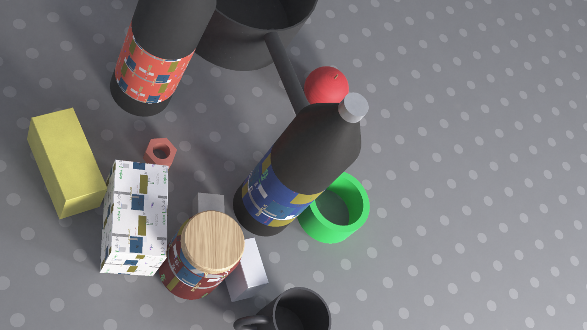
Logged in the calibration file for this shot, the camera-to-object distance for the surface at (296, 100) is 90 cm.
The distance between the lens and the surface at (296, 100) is 90 cm.
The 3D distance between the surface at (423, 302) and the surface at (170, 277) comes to 32.7 cm.
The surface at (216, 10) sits 93.1 cm from the camera.
